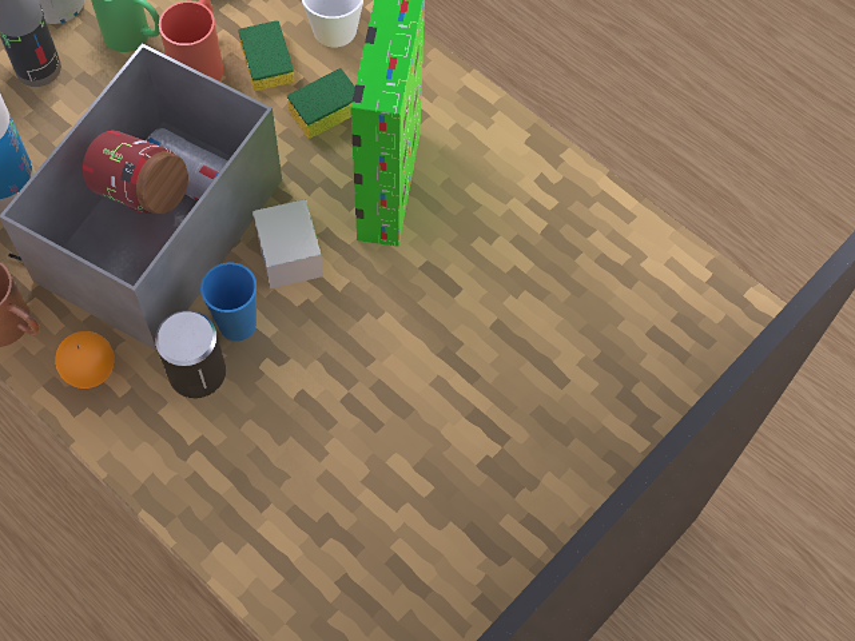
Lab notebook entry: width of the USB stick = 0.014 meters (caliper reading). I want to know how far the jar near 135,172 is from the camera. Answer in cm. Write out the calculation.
Real size ≈ 8.2 cm
Endpoints: (123, 204), (147, 142)
Apparent size = √((147 − 123)² + (204 − 142)²) = 66 px
Focal length ≈ 1310 px
Depth = focal length × real size / apparent size = 1310 × 8.2 / 66 = 162.8 cm
